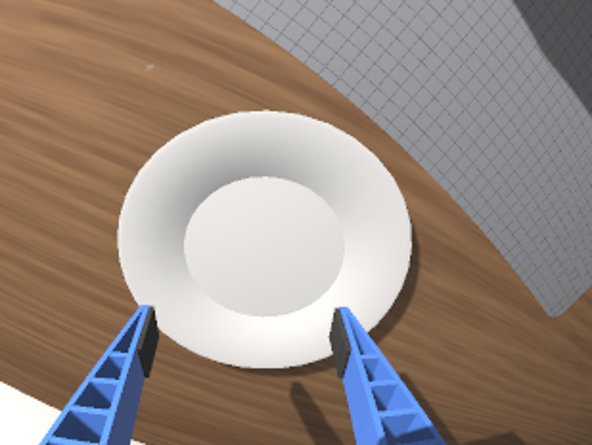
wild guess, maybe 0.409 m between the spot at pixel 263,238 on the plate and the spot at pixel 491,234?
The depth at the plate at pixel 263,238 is 0.195 m.
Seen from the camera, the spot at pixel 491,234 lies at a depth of 0.207 m.
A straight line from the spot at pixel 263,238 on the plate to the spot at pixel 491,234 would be 0.138 m long.
